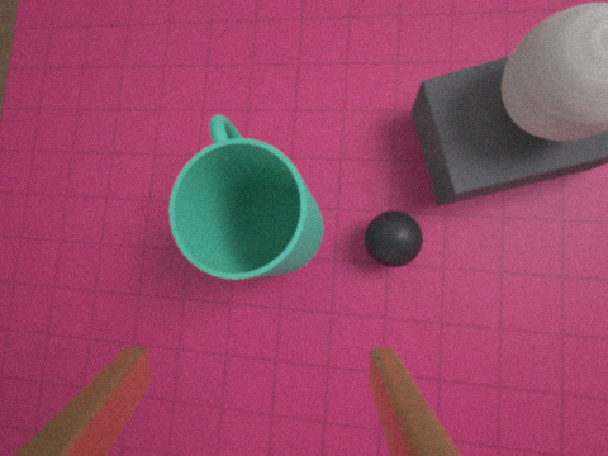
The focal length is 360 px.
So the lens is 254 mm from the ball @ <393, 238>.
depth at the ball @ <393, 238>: 254 mm.
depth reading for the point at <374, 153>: 305 mm.
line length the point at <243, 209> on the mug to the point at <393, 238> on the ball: 130 mm.
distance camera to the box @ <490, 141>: 243 mm.
